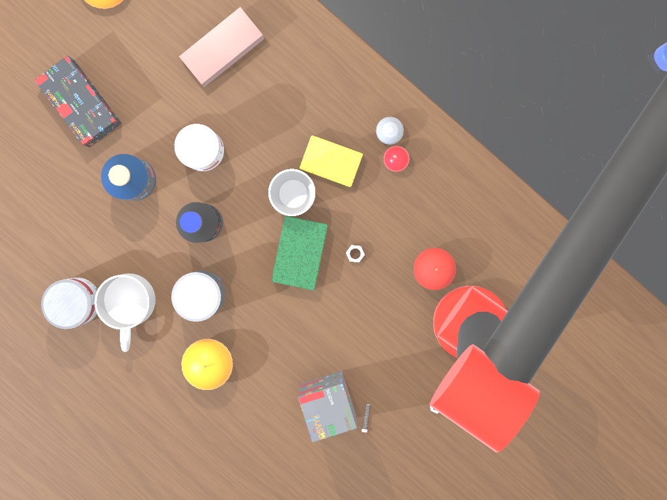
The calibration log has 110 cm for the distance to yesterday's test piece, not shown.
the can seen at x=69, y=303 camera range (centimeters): 227
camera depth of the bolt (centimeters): 238
